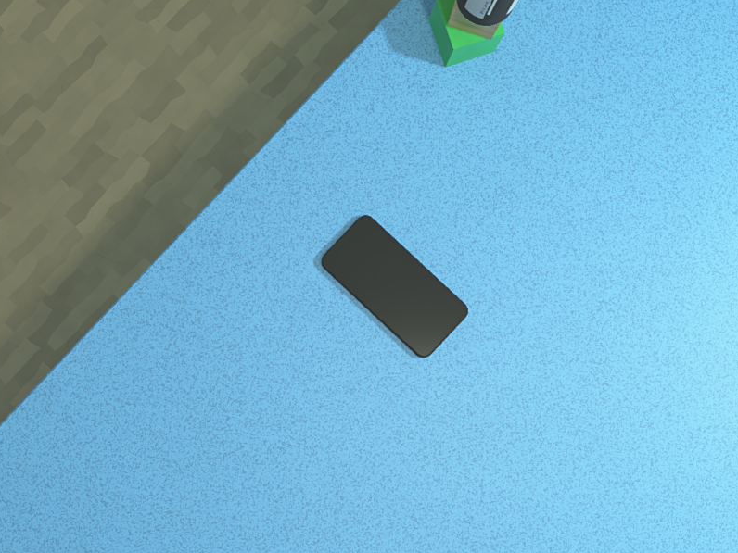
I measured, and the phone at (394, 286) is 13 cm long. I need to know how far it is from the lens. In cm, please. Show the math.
True size ≈ 13.0 cm (your figure)
Edge pixels: (341, 236), (447, 335)
Apparent size = √((447 - 341)² + (335 - 236)²) = 145 px
Focal length ≈ 1030 px
Distance = focal length · true size / apparent size = 1030 · 13.0 / 145 = 92.3 cm
